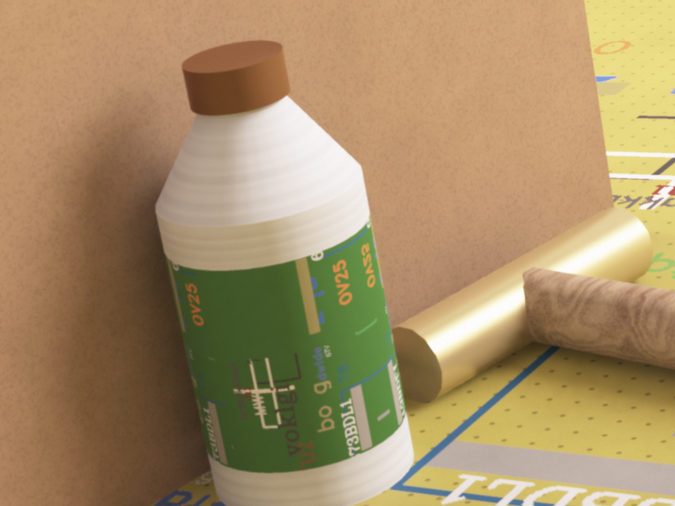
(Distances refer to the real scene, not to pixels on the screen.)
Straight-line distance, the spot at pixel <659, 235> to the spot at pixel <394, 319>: 12.3 centimeters.
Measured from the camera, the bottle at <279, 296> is 69.7 centimeters away.
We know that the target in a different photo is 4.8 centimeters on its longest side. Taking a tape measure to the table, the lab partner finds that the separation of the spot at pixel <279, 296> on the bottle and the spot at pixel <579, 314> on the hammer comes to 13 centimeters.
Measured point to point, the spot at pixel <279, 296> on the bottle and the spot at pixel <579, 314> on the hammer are 13 centimeters apart.
